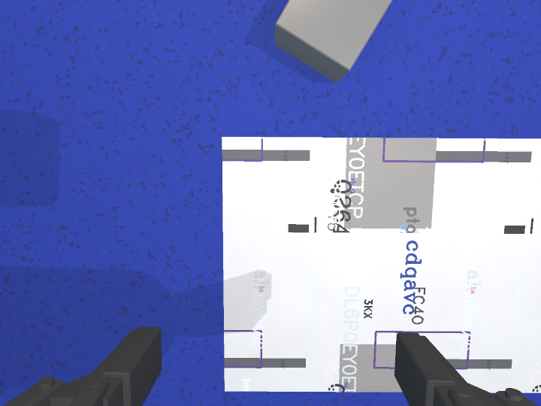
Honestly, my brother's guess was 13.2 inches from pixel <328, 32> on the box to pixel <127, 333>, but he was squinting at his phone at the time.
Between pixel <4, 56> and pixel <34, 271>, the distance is 6.5 inches.
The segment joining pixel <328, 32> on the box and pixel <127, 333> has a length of 10.8 inches.
